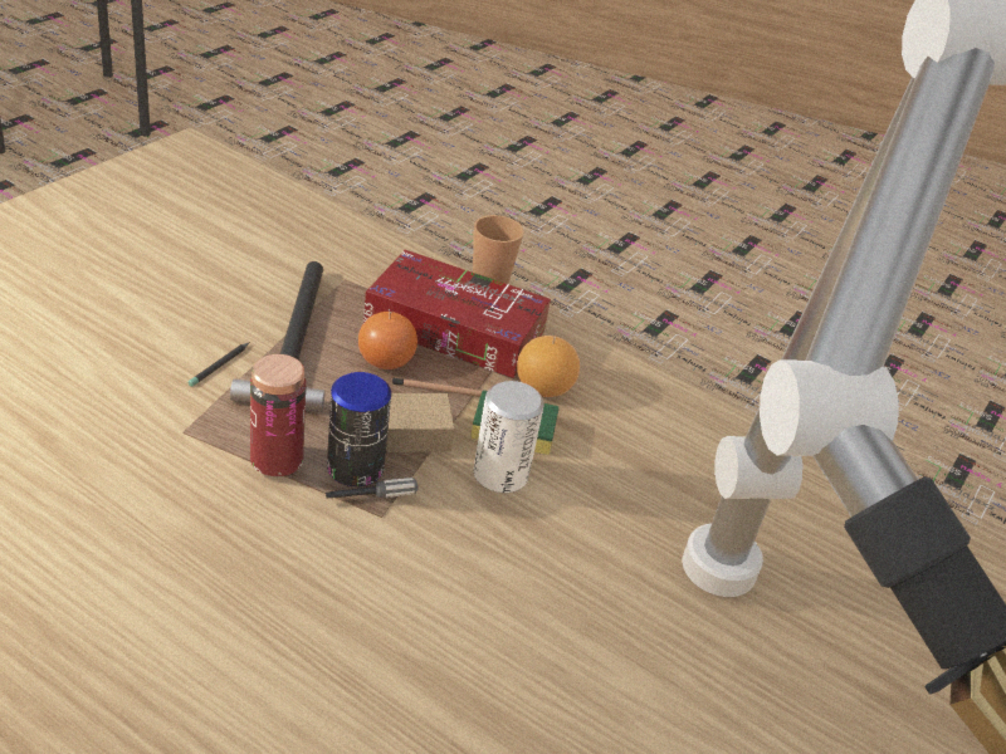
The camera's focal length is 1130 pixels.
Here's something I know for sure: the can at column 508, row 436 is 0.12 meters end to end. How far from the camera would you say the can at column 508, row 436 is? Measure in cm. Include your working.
Real span = 12.0 cm, as given
Endpoints: (496, 492), (518, 382)
Span in pixels = sqrt((518 - 496)**2 + (492 - 382)**2) = 112 px
Distance = focal length * real span / span in pixels = 1130 * 12.0 / 112 = 121.1 cm
